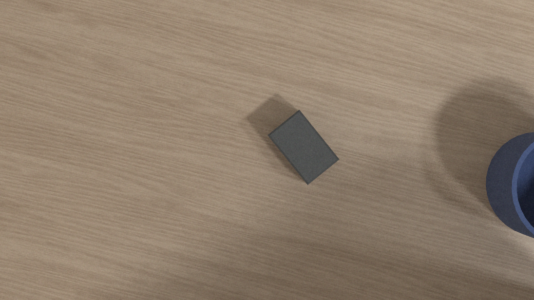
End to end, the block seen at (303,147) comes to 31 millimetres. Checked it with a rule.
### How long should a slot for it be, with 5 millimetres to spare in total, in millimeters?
That would be 36 millimetres.

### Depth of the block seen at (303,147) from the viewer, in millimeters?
It's 506 millimetres away.

